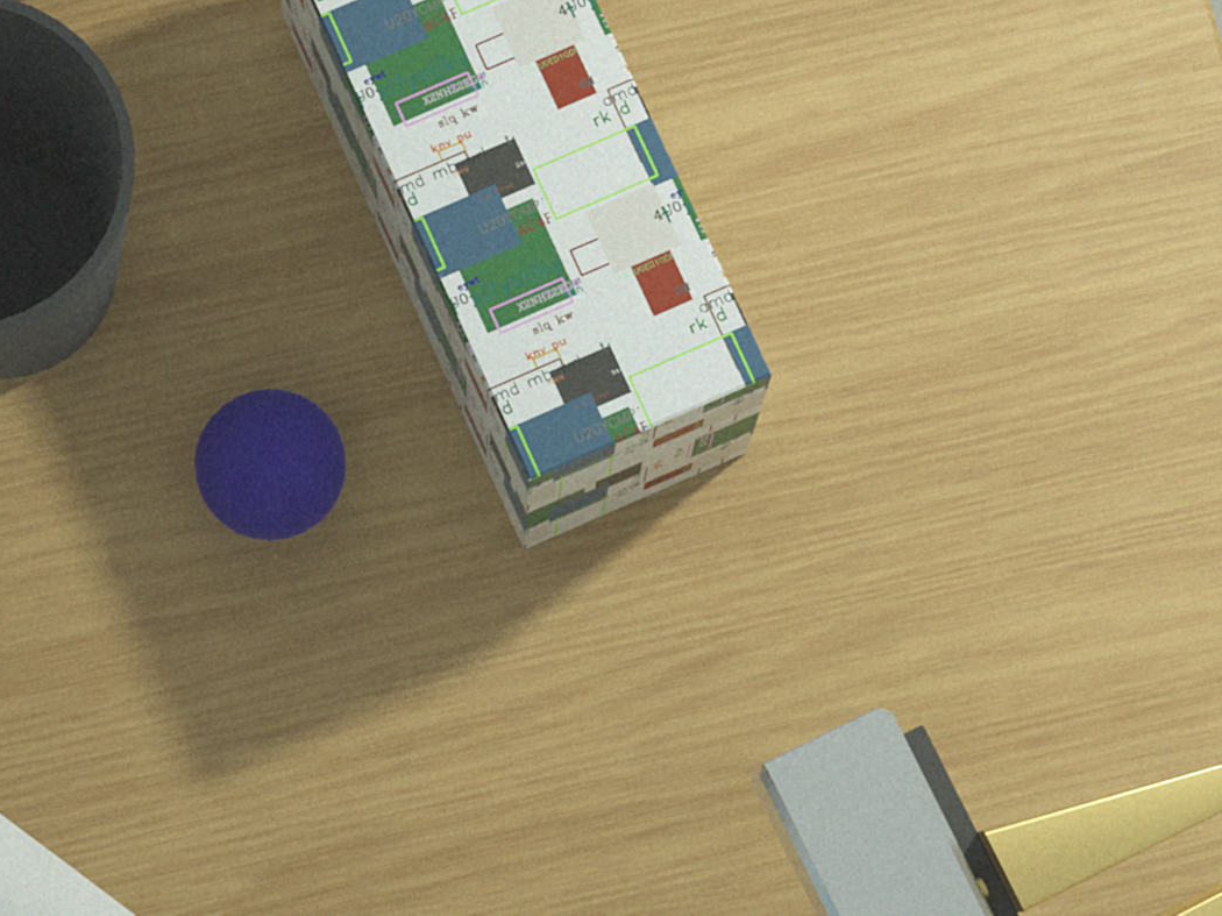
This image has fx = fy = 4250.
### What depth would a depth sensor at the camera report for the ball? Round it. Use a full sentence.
The camera depth at the ball is 1.09 metres.

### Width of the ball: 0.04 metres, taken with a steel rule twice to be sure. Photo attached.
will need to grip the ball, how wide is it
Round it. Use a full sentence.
The width of the ball is 0.04 metres.

